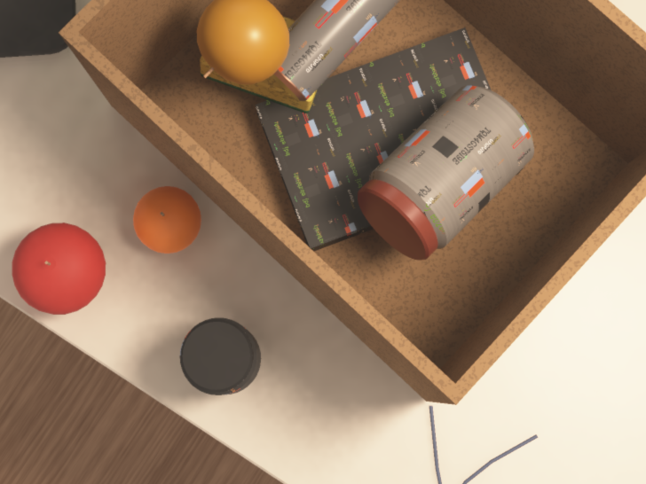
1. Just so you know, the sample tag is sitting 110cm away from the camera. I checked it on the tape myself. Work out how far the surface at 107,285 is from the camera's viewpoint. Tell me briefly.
It's 102.8cm away.
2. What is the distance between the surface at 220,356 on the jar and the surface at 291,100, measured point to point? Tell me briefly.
I get 23.7cm.
